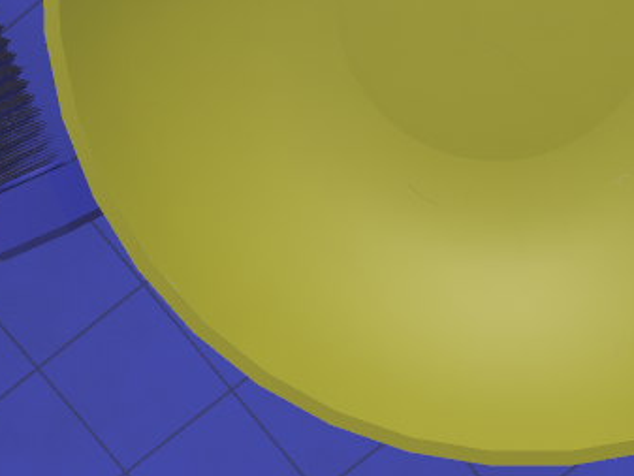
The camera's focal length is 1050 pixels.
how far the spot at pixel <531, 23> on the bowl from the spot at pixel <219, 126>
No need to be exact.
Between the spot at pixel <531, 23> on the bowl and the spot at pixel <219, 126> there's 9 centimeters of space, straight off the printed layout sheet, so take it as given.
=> 9 centimeters
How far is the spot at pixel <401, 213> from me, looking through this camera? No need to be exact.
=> 29 centimeters
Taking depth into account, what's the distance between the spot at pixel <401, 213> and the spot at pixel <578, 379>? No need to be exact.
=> 6 centimeters
